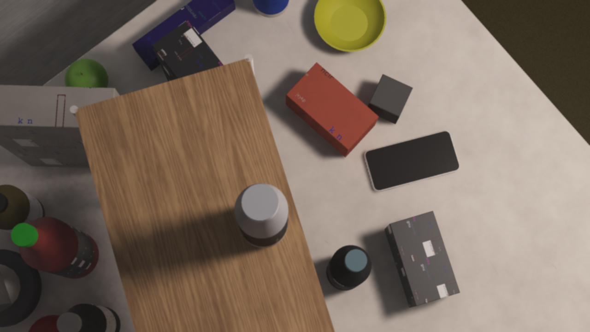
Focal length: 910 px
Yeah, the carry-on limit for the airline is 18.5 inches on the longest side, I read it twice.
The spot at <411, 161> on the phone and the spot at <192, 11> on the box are 17.2 inches apart.
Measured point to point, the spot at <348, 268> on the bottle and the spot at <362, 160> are 12 inches apart.
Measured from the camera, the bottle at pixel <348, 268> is 48.6 inches away.
